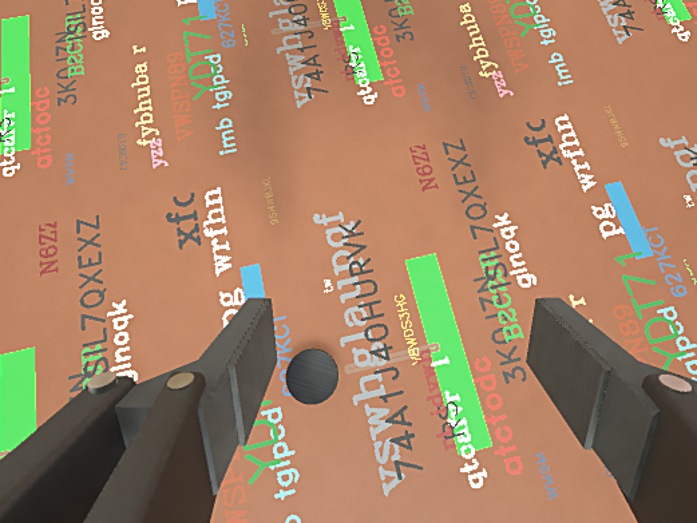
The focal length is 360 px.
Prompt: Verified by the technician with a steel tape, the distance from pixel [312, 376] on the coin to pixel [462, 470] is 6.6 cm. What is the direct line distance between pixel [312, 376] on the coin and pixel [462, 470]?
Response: Straight line: 6.6 cm.

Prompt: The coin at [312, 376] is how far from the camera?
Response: 14.4 cm from the camera.

